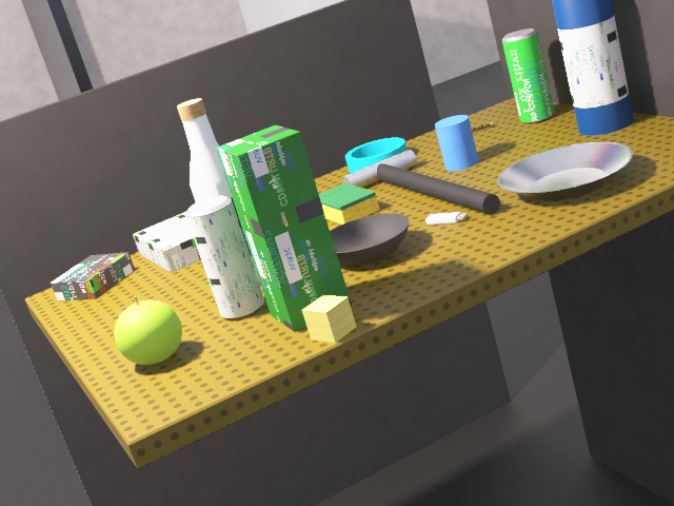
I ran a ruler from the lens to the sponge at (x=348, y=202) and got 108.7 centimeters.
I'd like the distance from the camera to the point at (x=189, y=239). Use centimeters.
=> roughly 111 centimeters
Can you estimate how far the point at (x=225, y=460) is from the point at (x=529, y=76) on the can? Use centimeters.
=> roughly 72.7 centimeters
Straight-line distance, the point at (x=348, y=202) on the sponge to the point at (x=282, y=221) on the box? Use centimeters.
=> roughly 24.3 centimeters
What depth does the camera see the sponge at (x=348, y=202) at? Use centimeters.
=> 108.7 centimeters
